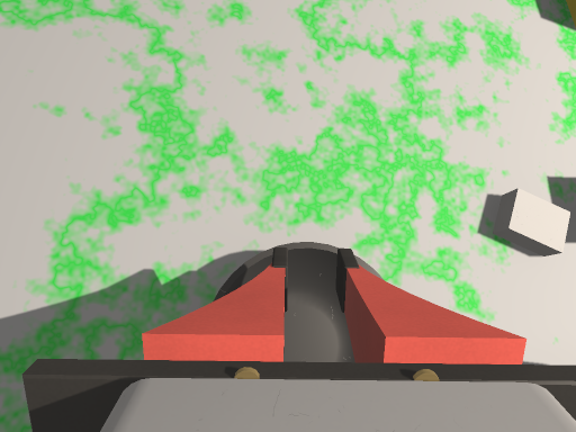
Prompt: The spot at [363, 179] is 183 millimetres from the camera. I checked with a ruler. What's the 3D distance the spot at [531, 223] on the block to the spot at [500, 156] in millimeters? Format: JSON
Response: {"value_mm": 37}

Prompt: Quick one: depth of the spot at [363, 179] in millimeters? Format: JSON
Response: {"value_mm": 183}

